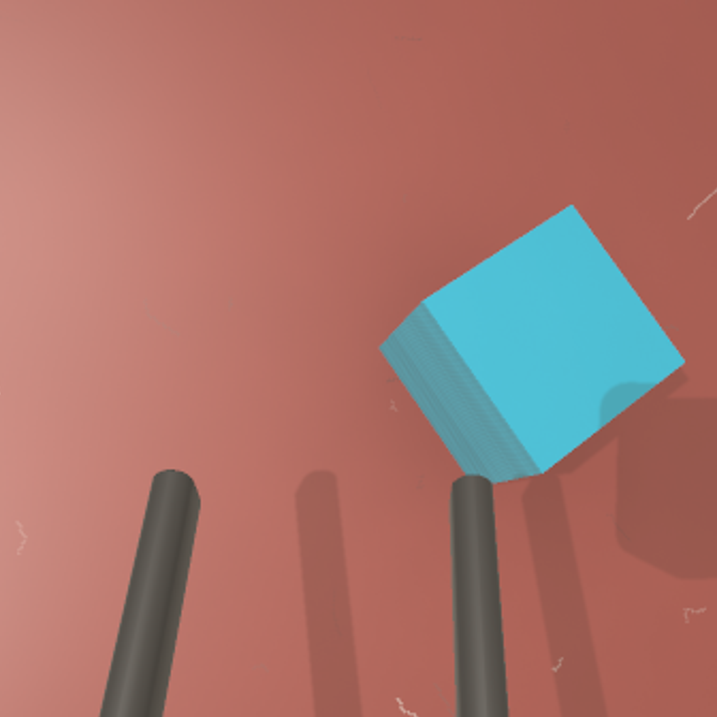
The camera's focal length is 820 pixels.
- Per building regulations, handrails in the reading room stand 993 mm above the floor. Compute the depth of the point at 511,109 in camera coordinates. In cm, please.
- The point at 511,109 is at a depth of 20.6 centimetres.
